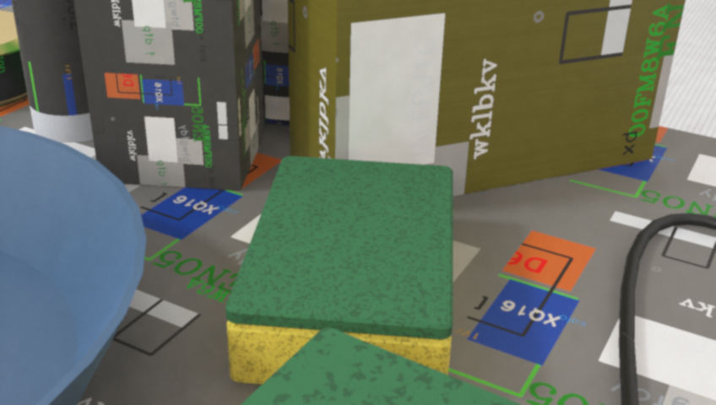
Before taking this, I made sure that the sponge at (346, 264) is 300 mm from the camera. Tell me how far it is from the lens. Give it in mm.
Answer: 300
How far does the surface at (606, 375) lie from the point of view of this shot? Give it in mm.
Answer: 301
